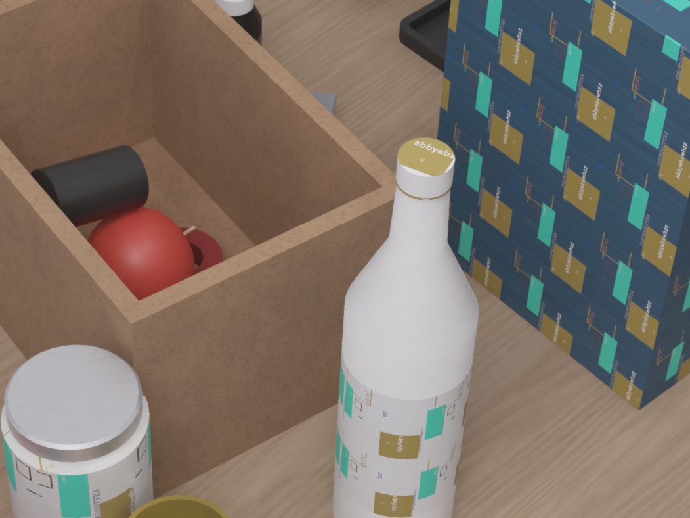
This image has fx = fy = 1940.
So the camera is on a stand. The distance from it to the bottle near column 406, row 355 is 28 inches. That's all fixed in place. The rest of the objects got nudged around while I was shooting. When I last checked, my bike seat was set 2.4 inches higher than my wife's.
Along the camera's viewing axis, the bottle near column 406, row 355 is 28 inches out.
